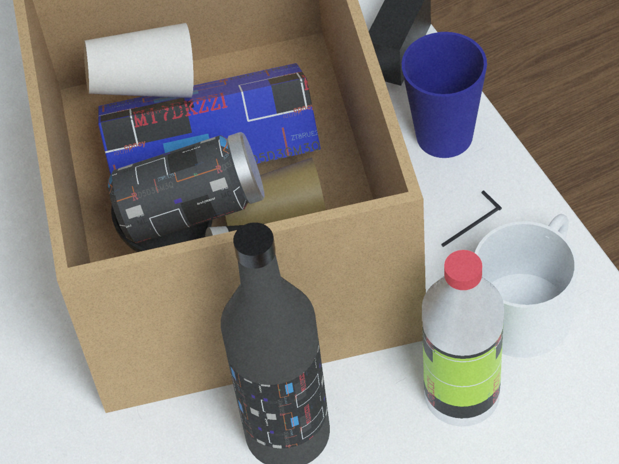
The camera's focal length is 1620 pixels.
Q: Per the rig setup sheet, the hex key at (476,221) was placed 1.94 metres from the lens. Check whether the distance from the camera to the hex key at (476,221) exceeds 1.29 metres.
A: Yes
